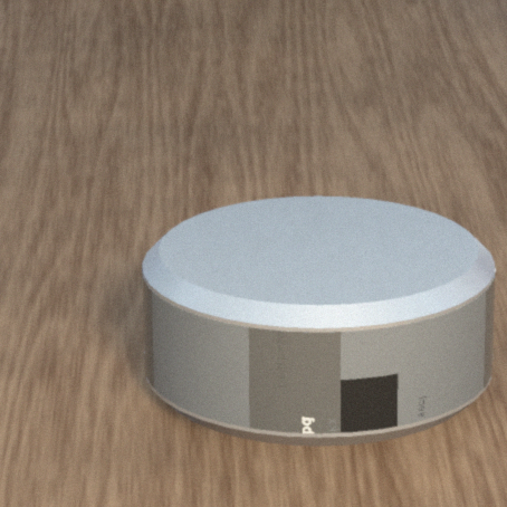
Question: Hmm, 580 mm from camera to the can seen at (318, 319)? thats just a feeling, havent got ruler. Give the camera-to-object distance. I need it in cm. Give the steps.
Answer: Actual size ≈ 8.3 cm
Endpoints: (143, 321), (493, 321)
Size in the image = 493 − 143 = 350 px
Focal length ≈ 2620 px
Depth = focal length × actual size / size in the image = 2620 × 8.3 / 350 = 62.1 cm
